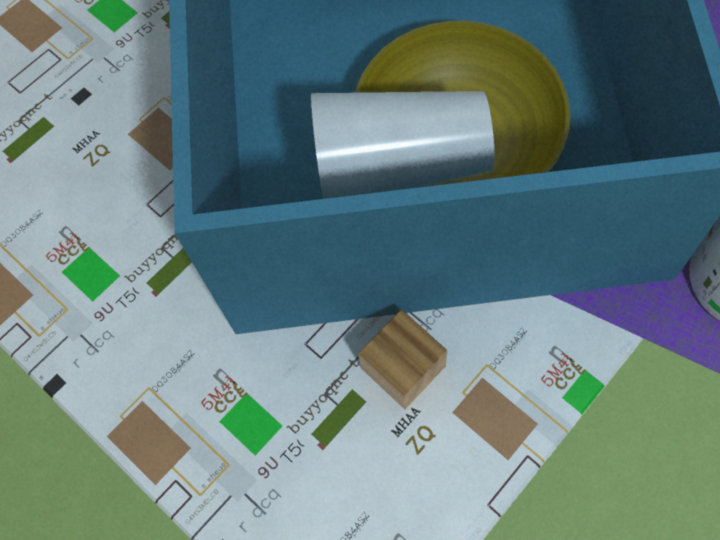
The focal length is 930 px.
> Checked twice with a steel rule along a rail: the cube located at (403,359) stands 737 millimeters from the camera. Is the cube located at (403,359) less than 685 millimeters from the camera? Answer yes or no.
No.
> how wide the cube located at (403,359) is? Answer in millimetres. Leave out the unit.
57
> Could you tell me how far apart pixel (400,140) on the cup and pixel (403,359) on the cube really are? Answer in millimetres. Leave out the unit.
172
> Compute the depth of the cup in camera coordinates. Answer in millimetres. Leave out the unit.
722
